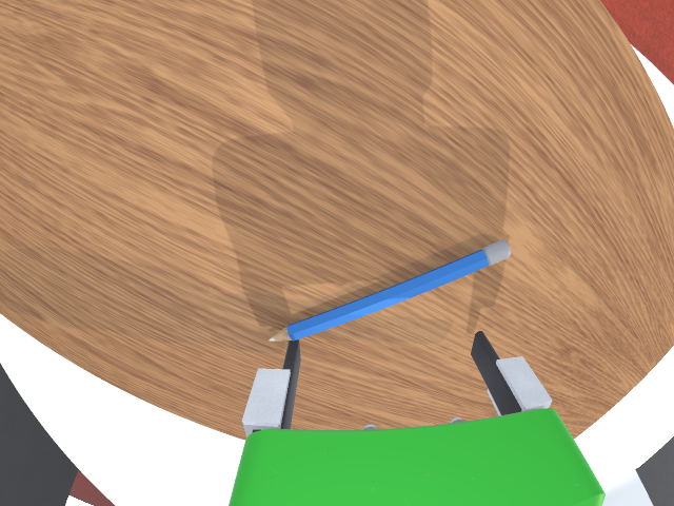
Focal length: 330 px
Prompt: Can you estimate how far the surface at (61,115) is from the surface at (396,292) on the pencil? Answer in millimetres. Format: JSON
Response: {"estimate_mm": 195}

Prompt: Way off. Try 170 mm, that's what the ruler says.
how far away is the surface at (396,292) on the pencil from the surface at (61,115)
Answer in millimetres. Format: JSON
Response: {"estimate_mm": 170}

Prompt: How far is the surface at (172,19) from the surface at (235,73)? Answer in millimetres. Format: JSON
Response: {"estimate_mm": 34}

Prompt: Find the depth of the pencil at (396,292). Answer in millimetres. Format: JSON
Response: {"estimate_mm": 142}

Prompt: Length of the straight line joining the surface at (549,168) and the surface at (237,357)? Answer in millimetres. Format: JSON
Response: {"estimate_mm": 182}

